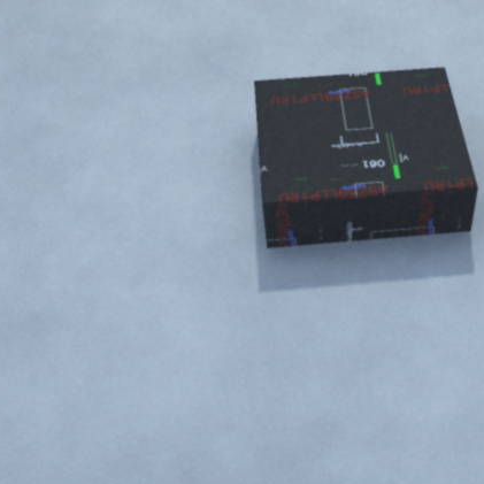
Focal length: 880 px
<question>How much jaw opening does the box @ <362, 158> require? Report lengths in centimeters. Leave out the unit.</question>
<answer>8.4</answer>
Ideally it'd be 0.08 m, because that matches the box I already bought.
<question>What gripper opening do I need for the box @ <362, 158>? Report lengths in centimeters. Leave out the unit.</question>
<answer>8.4</answer>
